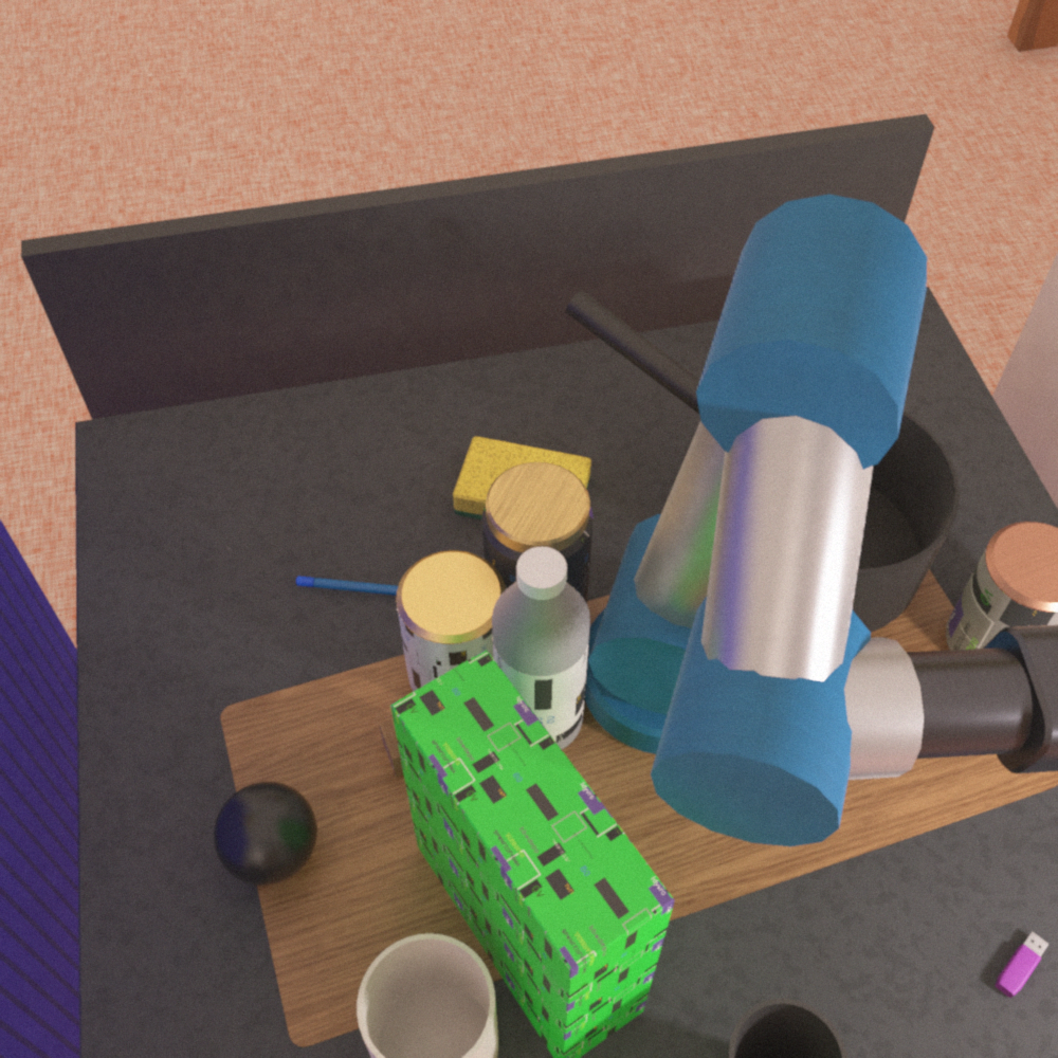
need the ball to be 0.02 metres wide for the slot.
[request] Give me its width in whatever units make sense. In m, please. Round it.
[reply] ~0.06 metres
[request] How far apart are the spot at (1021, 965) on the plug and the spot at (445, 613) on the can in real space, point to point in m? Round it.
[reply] ~0.43 metres
